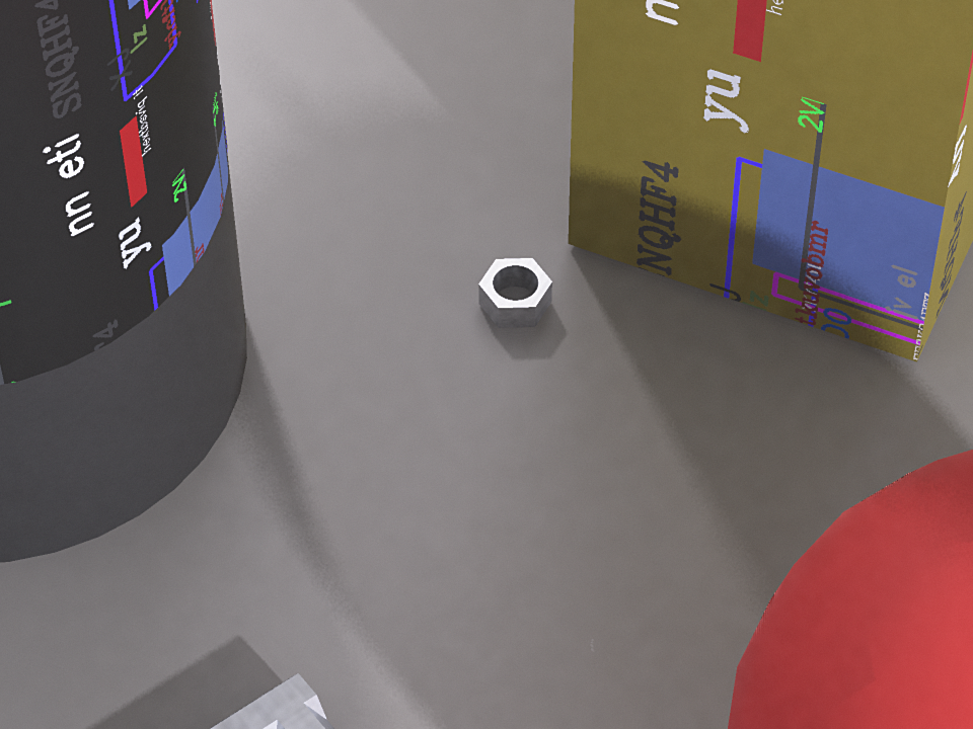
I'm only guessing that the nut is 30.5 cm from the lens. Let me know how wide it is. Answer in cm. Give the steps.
Depth ≈ 44.5 cm
Opposite edges: (479, 293), (551, 293)
Apparent size = 551 − 479 = 72 px
Focal length ≈ 2950 px
Real size = depth × apparent size / focal length = 44.5 × 72 / 2950 = 1.1 cm
